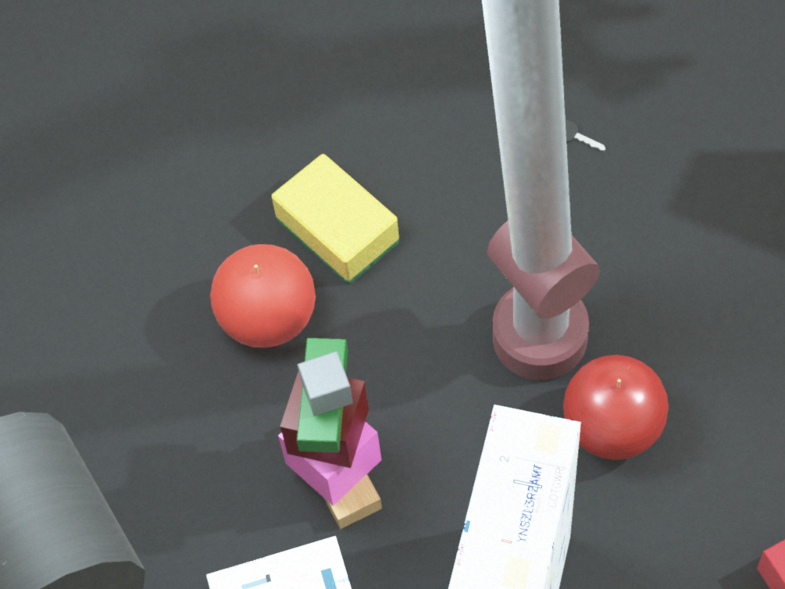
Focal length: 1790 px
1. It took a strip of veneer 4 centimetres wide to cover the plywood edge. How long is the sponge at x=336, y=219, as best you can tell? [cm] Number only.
10
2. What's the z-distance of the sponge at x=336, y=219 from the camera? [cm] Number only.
148
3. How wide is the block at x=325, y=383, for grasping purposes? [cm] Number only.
3
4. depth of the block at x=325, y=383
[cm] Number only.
126
